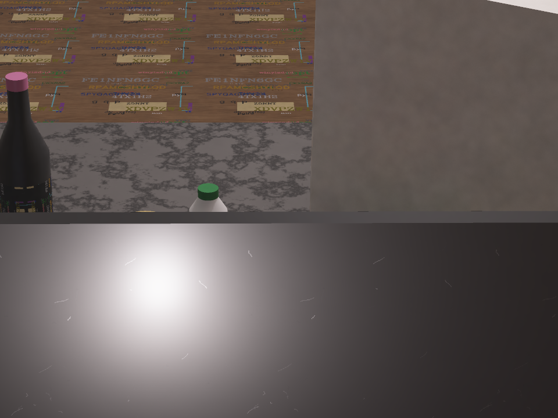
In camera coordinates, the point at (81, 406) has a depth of 1.23 m.
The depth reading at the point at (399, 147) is 1.95 m.
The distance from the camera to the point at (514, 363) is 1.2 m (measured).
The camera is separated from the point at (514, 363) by 1.2 m.
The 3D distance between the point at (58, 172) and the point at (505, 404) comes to 1.26 m.
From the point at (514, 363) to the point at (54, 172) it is 1.27 m.
